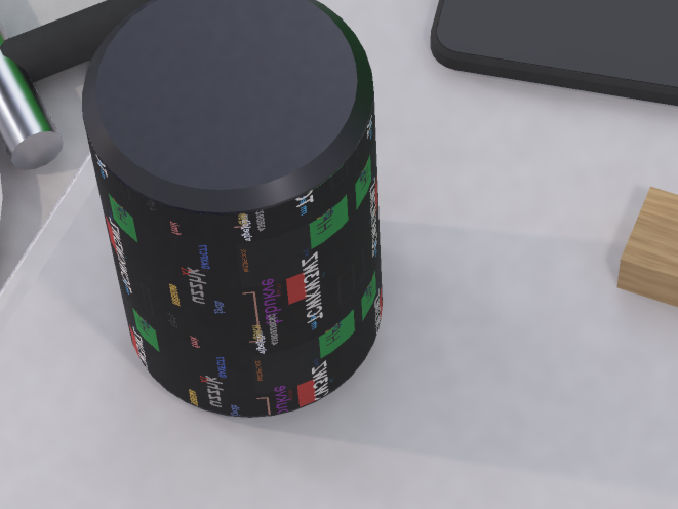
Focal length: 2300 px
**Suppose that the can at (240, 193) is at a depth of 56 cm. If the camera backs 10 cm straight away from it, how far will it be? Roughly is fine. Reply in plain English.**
Going by the figure you gave, it's 66 cm.

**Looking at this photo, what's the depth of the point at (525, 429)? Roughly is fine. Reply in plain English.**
It's 64 cm away.

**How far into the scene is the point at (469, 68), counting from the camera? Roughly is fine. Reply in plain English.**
71 cm from the camera.

